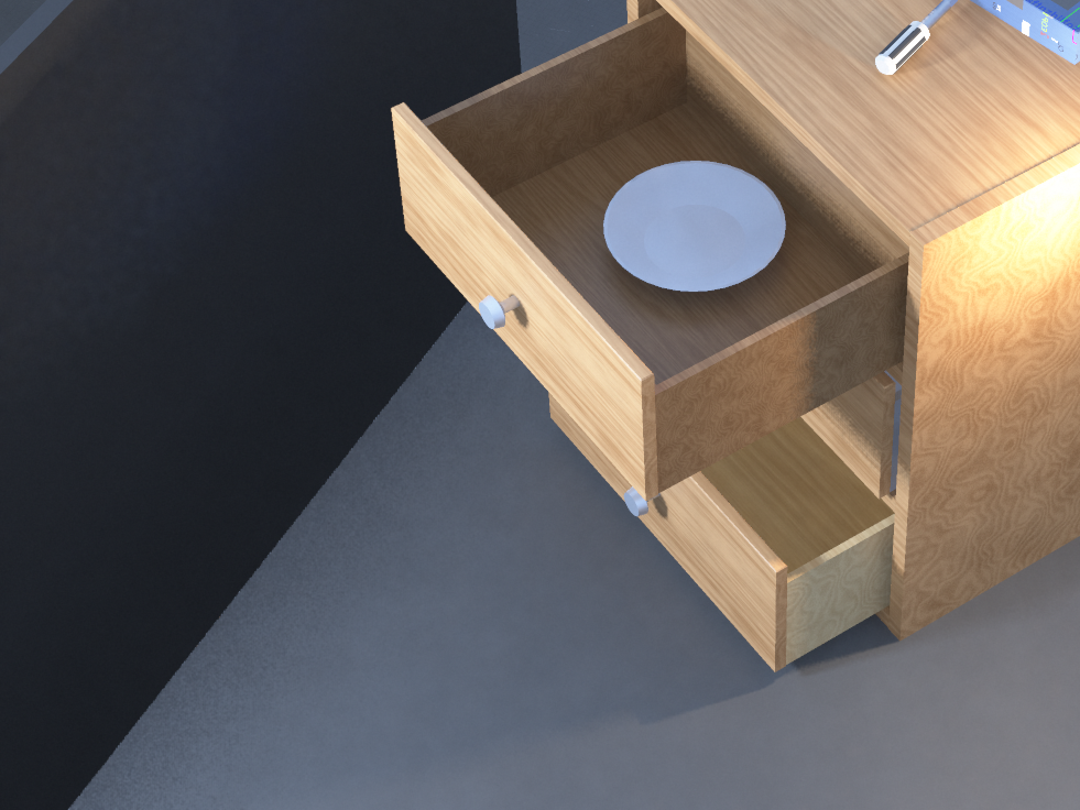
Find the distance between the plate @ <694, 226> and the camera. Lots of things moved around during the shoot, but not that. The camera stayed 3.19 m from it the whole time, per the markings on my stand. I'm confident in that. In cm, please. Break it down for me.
Distance = 319.0 cm (from the question)
Answer: 319.0 cm
